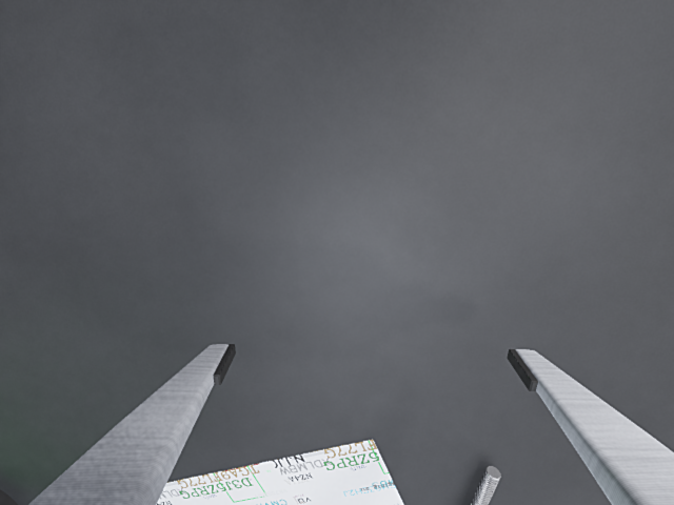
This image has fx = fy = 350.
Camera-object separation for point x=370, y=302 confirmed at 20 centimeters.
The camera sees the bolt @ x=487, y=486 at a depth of 23.2 centimeters.
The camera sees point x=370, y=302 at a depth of 20 centimeters.
